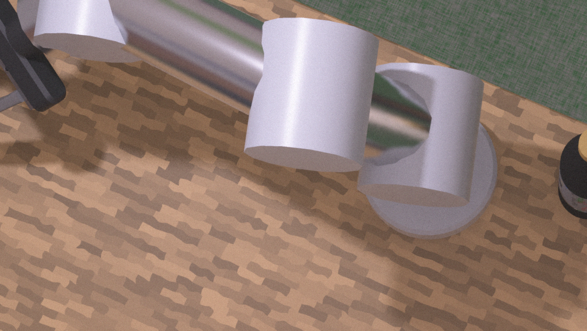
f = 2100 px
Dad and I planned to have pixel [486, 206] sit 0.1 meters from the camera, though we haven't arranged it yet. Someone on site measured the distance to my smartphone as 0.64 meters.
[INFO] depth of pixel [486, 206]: 2.07 meters.
